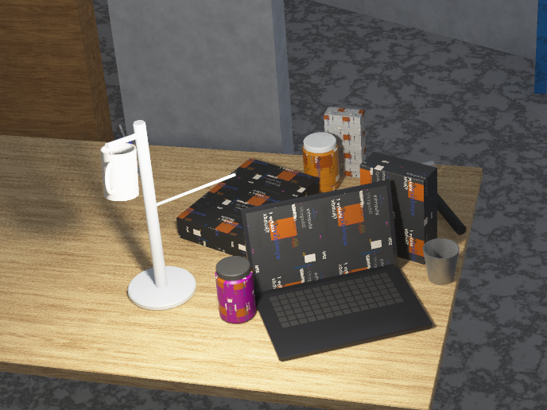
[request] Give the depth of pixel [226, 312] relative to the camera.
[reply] 2.76 meters
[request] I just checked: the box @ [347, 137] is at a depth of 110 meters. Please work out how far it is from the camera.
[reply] Roughly 3.17 meters. The 110 meters figure must have the wrong number or unit.
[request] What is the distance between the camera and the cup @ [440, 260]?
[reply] 2.79 meters
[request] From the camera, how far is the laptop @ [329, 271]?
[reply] 2.85 meters
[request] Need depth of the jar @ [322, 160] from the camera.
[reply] 3.12 meters
